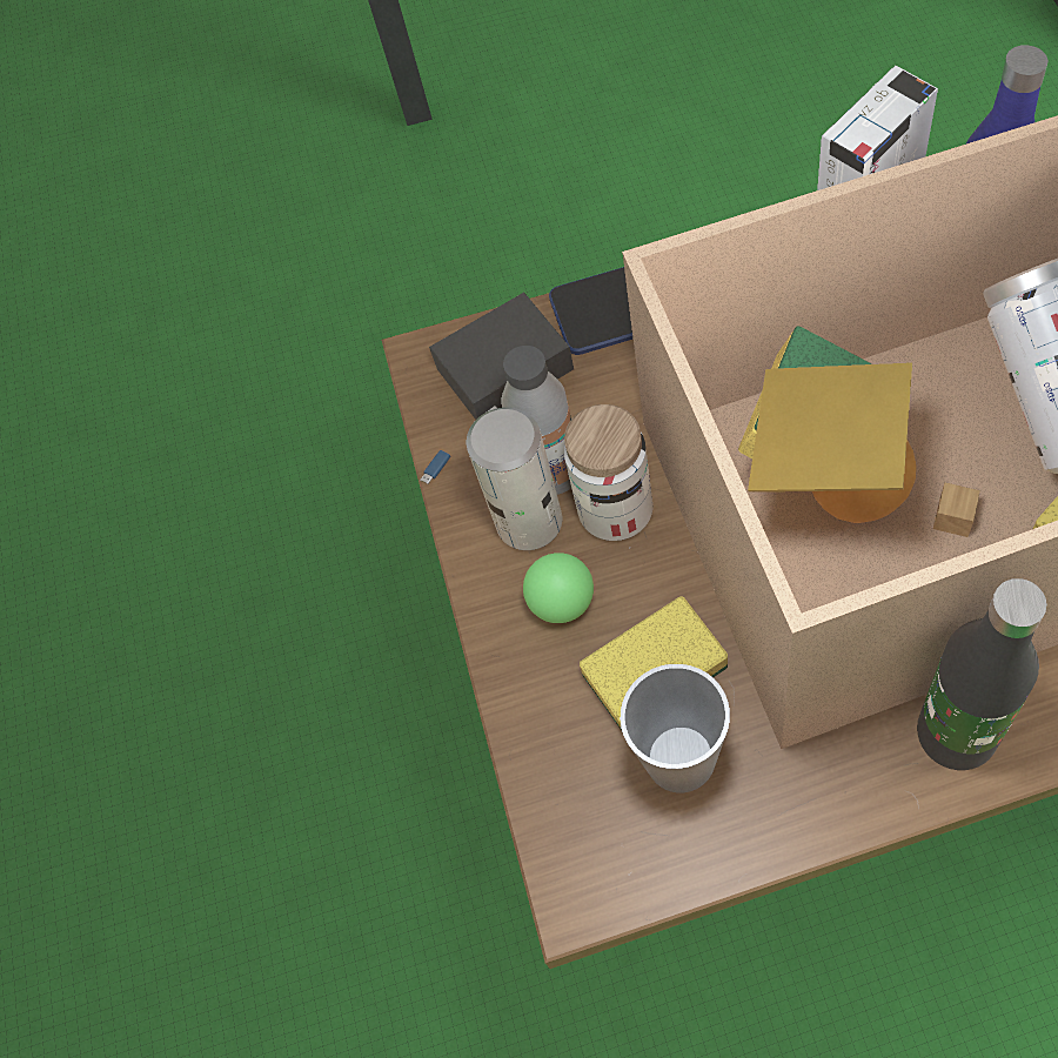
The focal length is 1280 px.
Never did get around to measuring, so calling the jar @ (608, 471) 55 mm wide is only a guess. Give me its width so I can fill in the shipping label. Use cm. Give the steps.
Distance from the camera ≈ 93.2 cm
Edges: (570, 478), (647, 465)
Apparent size = sqrt((647 - 570)^2 + (478 - 465)^2) = 78 px
Actual size = distance from the camera * apparent size / focal length = 93.2 * 78 / 1280 = 5.7 cm
